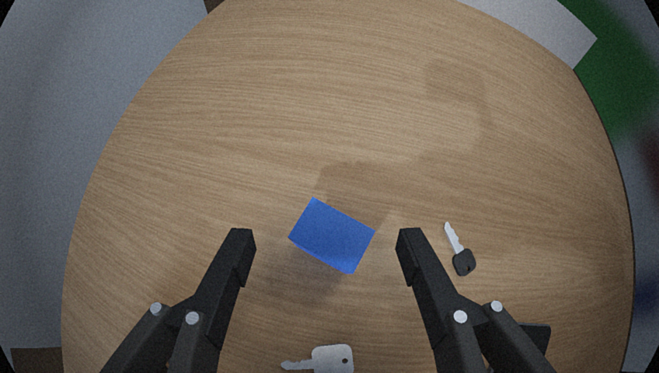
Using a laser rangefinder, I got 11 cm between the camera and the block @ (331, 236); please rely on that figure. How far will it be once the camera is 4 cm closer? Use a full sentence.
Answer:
Going by the figure you gave, it's 7 cm.
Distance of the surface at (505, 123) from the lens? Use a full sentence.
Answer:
Along the camera's viewing axis, the surface at (505, 123) is 19.5 cm out.
